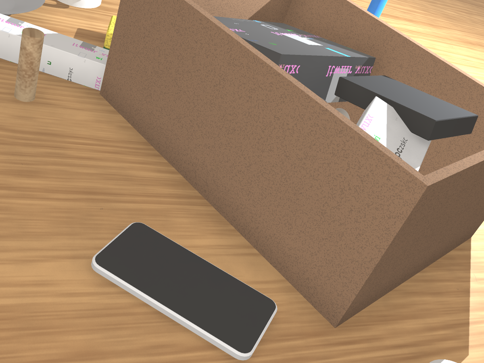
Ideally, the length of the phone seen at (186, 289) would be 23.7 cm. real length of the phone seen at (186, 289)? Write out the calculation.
Distance ~ 50.0 cm
Edge pixels: (109, 242), (263, 334)
Size in the image = sqrt((263 - 109)**2 + (334 - 242)**2) = 179 px
Focal length ~ 580 px
True size = distance * size in the image / focal length = 50.0 * 179 / 580 = 15.4 cm
